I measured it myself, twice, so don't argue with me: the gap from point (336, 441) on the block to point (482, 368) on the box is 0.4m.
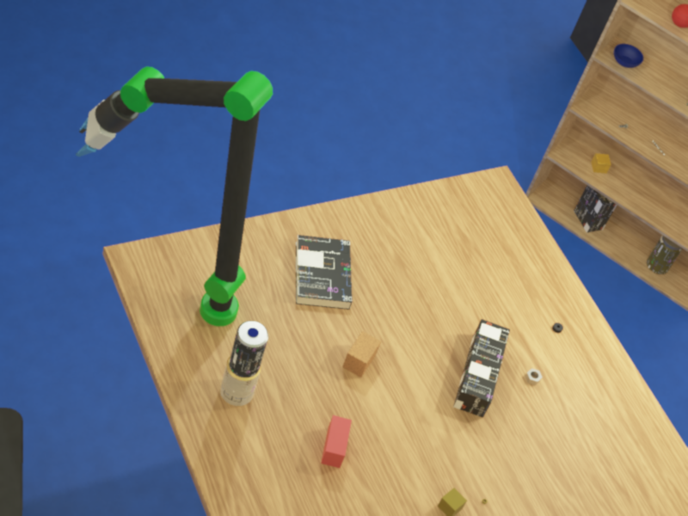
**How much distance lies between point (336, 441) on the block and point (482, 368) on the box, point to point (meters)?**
The stated value is 0.4m.

